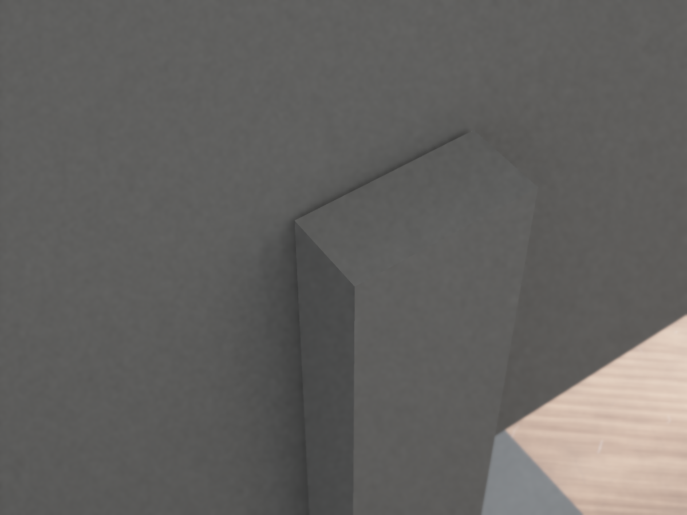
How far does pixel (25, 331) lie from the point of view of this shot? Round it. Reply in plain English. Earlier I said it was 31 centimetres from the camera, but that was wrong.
Maybe 26 centimetres.
